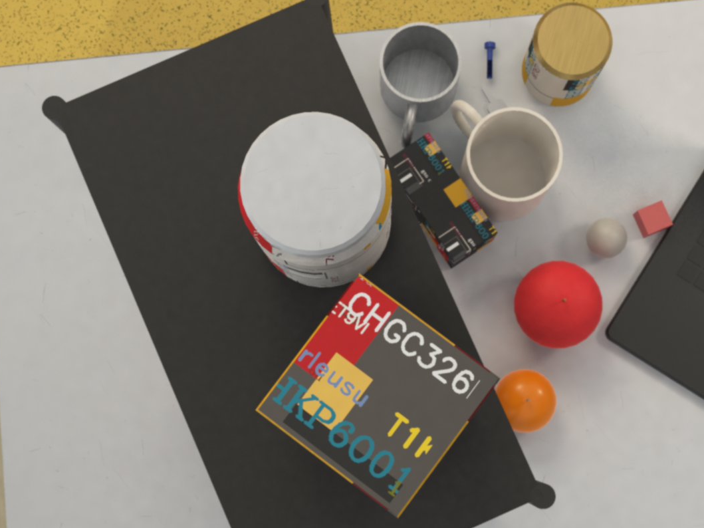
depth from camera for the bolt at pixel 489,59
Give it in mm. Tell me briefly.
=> Depth: 1312 millimeters.
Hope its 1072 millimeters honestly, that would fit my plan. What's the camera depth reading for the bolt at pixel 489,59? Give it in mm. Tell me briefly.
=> 1312 millimeters or so.
